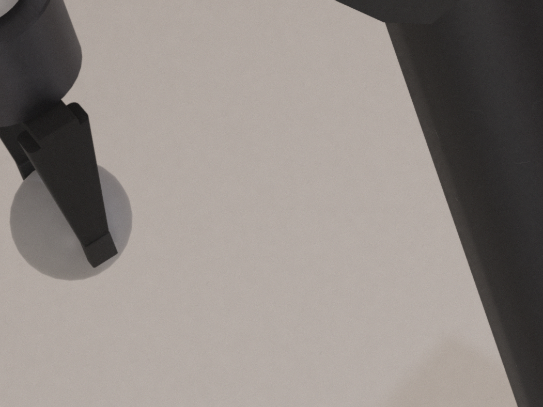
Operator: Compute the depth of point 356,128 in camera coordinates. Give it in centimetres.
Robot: 239 centimetres.
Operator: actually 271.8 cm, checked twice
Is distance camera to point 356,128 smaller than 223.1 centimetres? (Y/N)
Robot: N.
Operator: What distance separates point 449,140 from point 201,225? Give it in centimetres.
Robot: 188.3 centimetres.
